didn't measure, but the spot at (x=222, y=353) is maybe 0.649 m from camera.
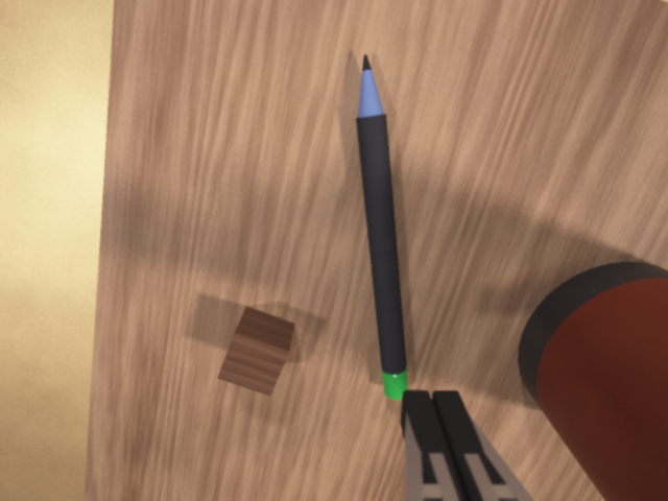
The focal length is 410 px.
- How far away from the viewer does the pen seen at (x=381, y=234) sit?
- 0.13 m
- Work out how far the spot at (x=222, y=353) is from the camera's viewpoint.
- 0.154 m
